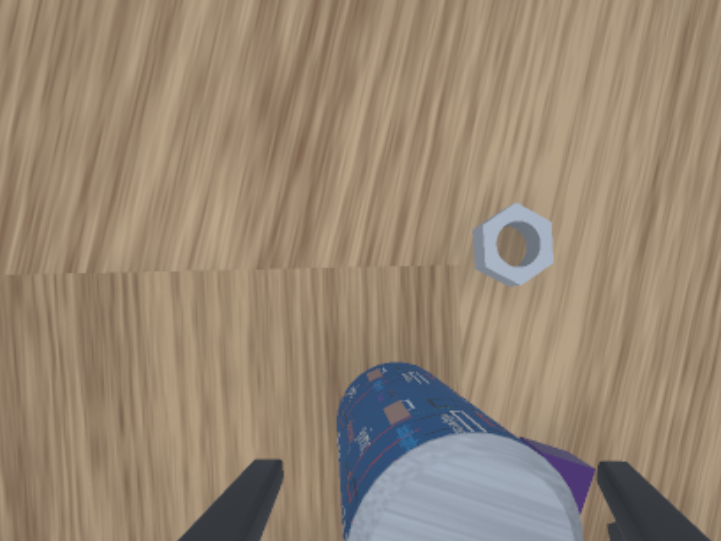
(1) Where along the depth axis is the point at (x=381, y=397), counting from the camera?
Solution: Approx. 0.164 m.
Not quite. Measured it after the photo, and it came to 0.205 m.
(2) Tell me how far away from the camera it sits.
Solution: 0.205 m.
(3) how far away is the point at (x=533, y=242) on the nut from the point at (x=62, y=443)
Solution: Approx. 0.277 m.
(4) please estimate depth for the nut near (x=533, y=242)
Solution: Approx. 0.292 m.
